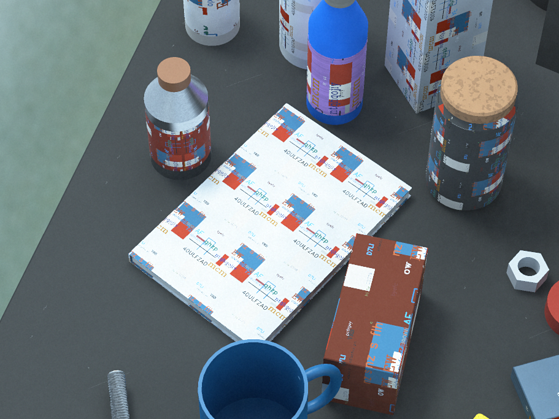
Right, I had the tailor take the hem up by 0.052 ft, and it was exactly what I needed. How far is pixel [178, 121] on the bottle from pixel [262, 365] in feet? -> 0.8 ft
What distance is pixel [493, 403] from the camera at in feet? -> 4.8 ft
